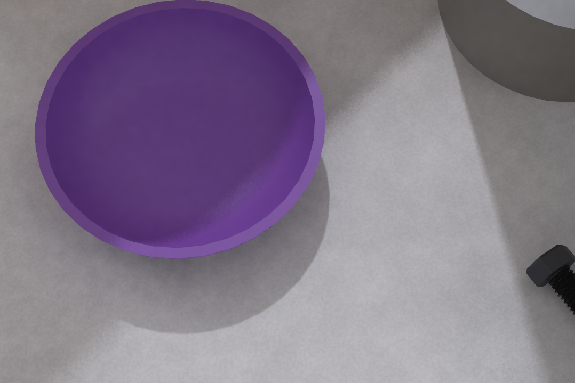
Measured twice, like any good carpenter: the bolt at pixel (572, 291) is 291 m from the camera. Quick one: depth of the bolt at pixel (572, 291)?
It looks closer to 291 millimeters, so I'd double-check that 291 m.

